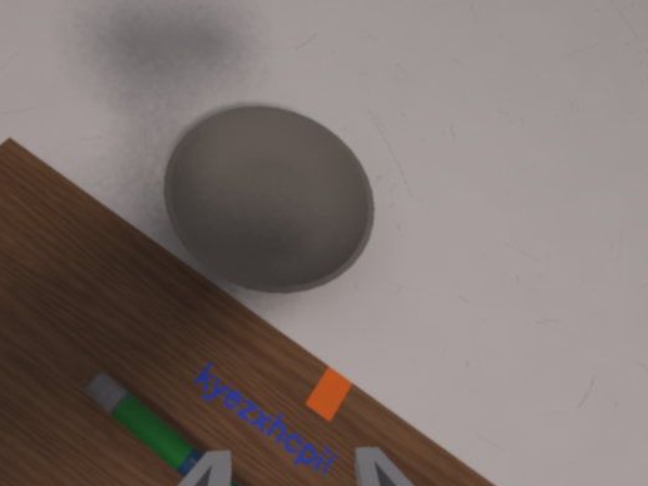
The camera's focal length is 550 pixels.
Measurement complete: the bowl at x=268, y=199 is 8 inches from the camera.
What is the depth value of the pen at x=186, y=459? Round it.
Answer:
The z-distance from the camera to the pen at x=186, y=459 is 6 inches.
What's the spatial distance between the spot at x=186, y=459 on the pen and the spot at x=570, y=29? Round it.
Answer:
The Euclidean distance from the spot at x=186, y=459 on the pen to the spot at x=570, y=29 measures 11 inches.
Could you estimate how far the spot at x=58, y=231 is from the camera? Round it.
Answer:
The camera is separated from the spot at x=58, y=231 by 7 inches.
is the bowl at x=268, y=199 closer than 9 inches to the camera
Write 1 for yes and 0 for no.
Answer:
1
